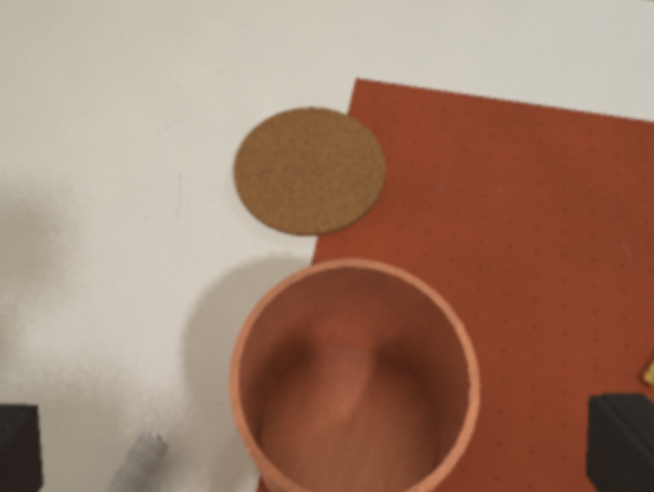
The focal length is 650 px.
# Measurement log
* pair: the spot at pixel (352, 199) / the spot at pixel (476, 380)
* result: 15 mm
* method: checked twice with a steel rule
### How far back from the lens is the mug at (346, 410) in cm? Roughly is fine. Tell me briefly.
I'd say 31 cm.

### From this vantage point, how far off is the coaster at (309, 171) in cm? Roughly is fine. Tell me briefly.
36 cm or so.

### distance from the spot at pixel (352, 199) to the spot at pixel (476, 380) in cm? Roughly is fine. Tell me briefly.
That 15 mm doesn't fit this picture. I'd estimate 15 cm.

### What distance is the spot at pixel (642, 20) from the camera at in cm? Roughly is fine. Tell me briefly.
About 42 cm from the camera.

